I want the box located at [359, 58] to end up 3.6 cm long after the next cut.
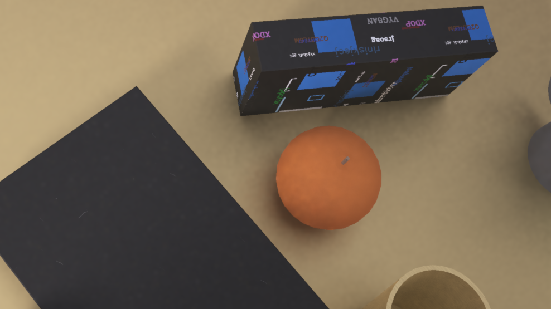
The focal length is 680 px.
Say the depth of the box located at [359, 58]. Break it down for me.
True size ≈ 19.7 cm
Endpoints: (233, 70), (496, 44)
Size in pixels = √((496 − 233)² + (70 − 44)²) = 264 px
Distance = focal length × true size ÷ size in pixels = 680 × 19.7 ÷ 264 = 50.7 cm
